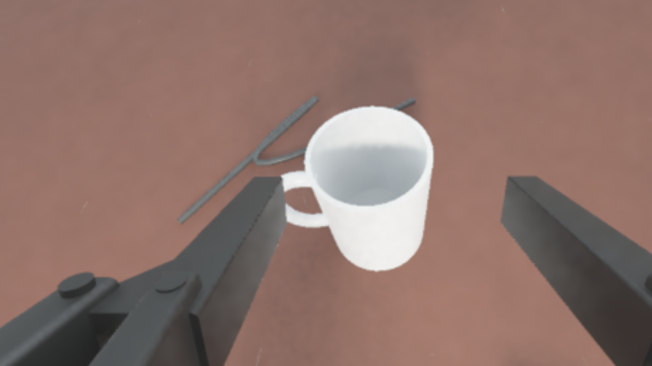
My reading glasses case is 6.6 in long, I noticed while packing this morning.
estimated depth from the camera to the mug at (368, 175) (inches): 11.2
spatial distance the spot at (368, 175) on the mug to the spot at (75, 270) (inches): 10.8
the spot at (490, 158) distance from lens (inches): 11.8
